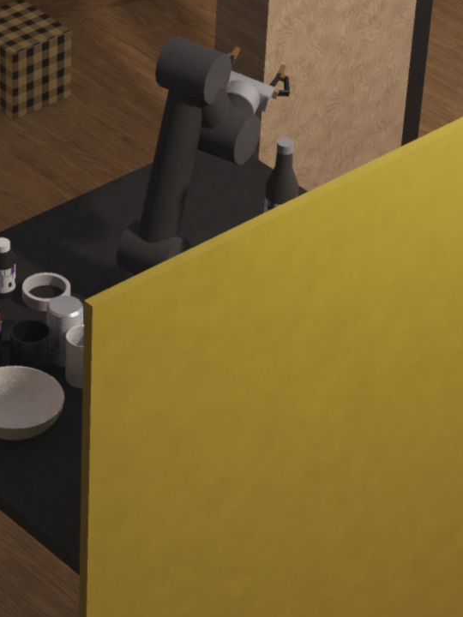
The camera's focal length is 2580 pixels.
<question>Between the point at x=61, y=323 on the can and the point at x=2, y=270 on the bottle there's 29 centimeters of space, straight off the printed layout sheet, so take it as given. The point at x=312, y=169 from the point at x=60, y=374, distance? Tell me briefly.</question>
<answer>Straight line: 149 centimeters.</answer>
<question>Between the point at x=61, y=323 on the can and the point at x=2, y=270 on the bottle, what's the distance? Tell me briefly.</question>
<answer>29 centimeters</answer>
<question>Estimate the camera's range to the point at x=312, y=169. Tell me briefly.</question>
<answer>Depth: 694 centimeters.</answer>
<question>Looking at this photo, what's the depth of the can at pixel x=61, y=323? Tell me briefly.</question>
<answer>561 centimeters.</answer>
